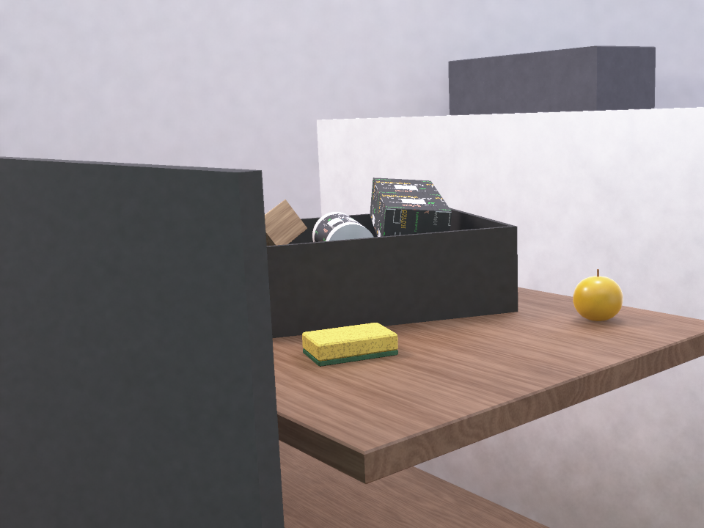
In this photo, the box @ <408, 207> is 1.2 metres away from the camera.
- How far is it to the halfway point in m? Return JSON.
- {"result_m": 0.6}
